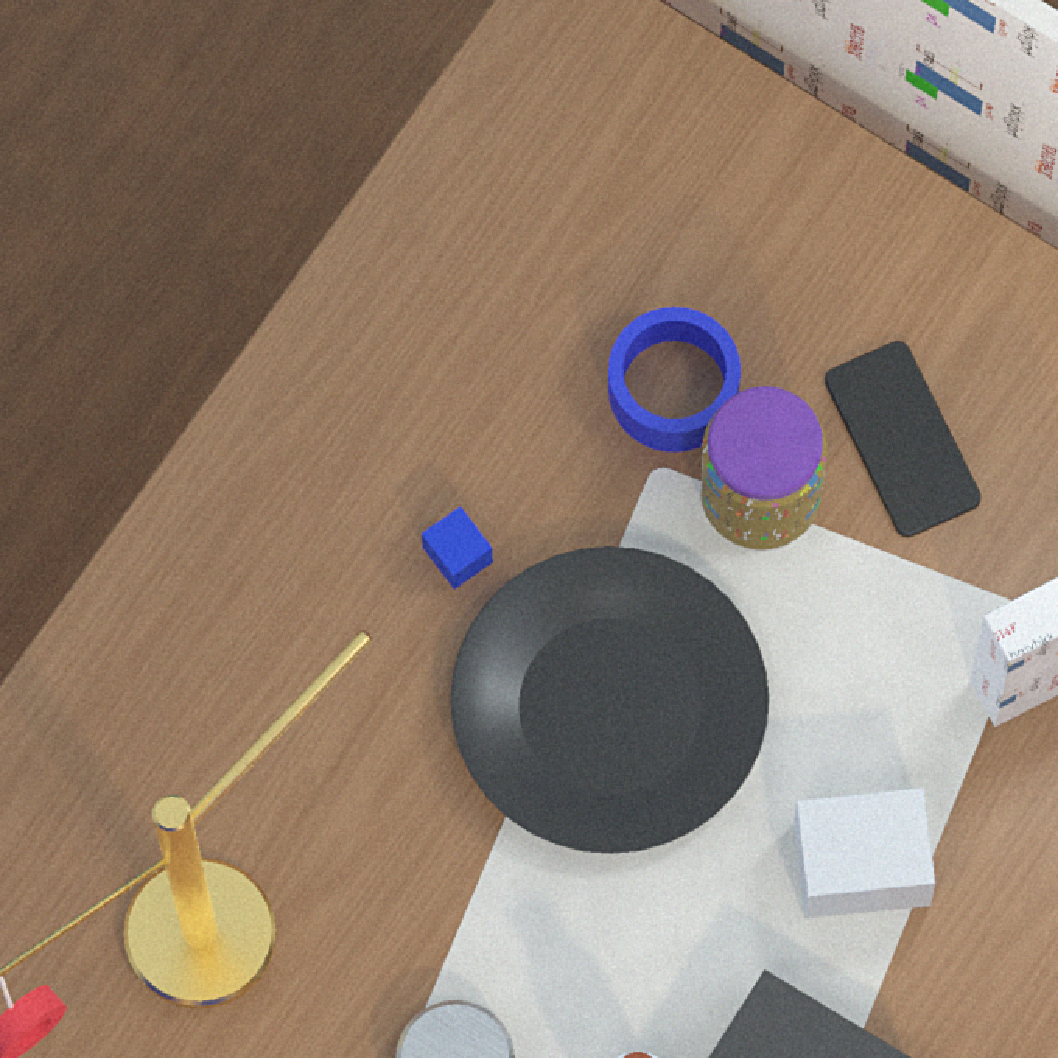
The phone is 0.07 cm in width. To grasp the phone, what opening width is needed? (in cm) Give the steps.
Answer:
0.07 cm can't be right, so I'll go by the picture.
Depth ~ 500.3 cm
Edge pixels: (862, 458), (943, 419)
Span in pixels = sqrt((943 - 862)**2 + (458 - 419)**2) = 90 px
Focal length ~ 6790 px
Real span = depth * span in pixels / focal length = 500.3 * 90 / 6790 = 6.6 cm
